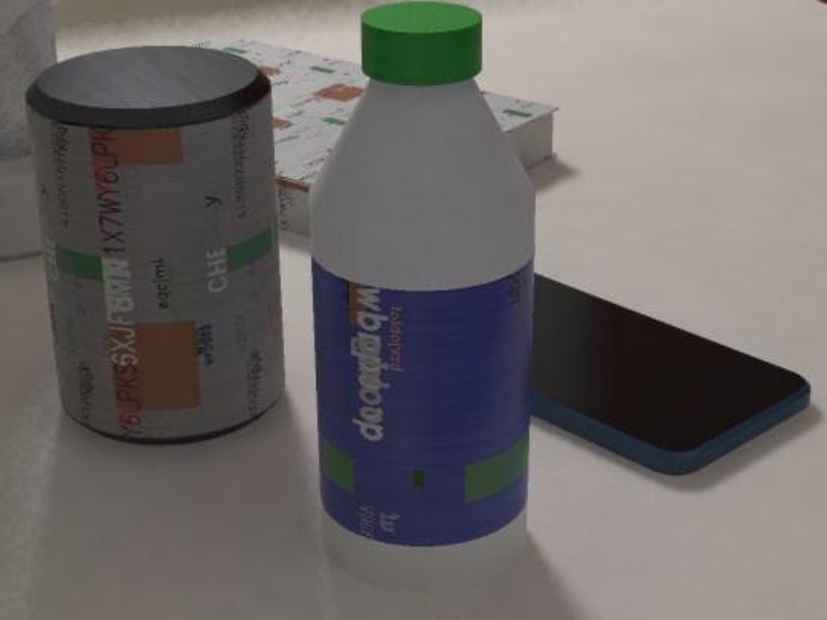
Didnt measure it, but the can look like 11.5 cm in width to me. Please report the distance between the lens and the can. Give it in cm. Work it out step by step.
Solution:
Physical size ≈ 7.2 cm
Endpoints: (43, 252), (278, 238)
Size in pixels = √((278 - 43)² + (252 - 238)²) = 235 px
Focal length ≈ 1640 px
Depth = focal length · physical size / size in pixels = 1640 · 7.2 / 235 = 50.2 cm
